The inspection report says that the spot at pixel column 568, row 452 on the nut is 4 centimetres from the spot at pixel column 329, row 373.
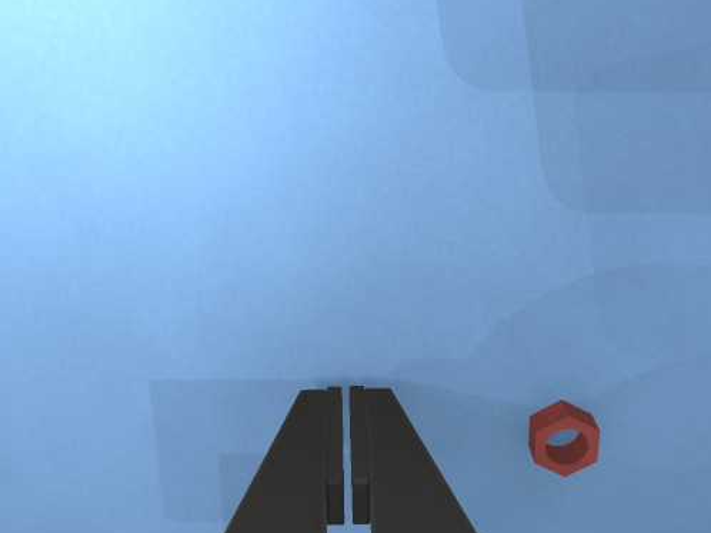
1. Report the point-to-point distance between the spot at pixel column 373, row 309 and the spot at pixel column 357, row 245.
1 centimetre.
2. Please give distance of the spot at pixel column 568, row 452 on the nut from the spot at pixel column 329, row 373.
4 centimetres.
